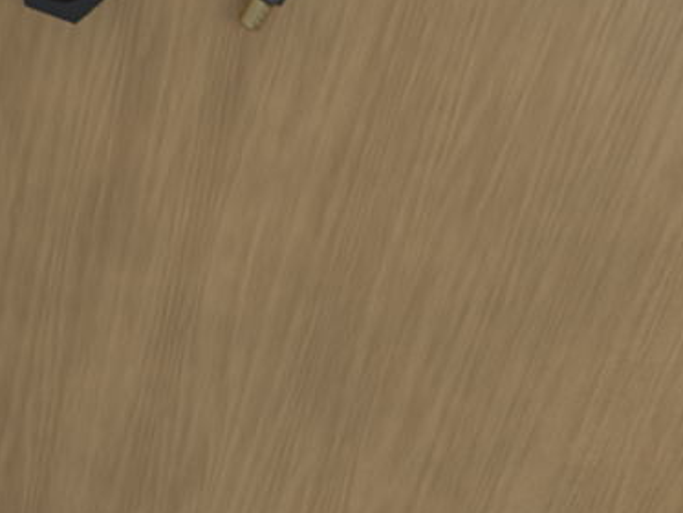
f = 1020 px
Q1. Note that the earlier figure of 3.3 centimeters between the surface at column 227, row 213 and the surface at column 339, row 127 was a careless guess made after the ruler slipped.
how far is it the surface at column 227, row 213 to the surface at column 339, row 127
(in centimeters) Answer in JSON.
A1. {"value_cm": 6}

